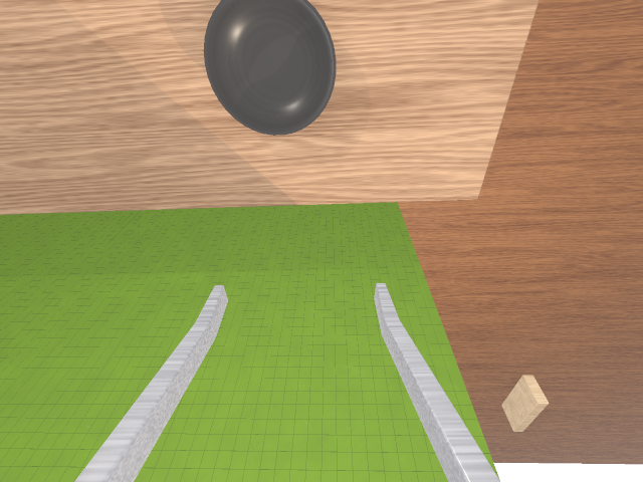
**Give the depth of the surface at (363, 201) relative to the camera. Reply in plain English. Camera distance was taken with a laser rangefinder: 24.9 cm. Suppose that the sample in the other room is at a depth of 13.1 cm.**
According to the information above, 24.9 cm.

